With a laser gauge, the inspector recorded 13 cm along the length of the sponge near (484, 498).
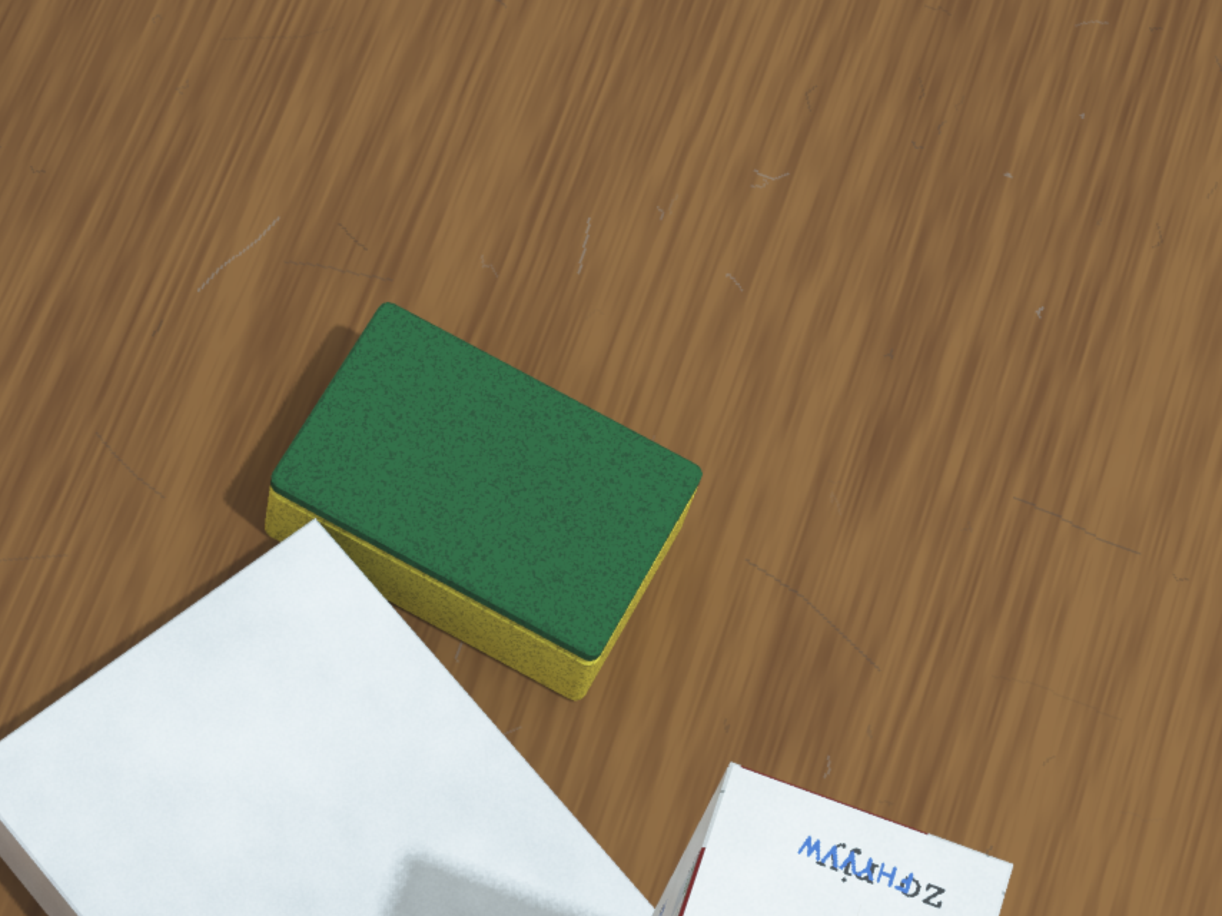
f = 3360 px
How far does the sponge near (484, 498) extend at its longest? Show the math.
True size ≈ 13.0 cm (your figure)
No estimate is needed, so the answer is 13.0 cm.
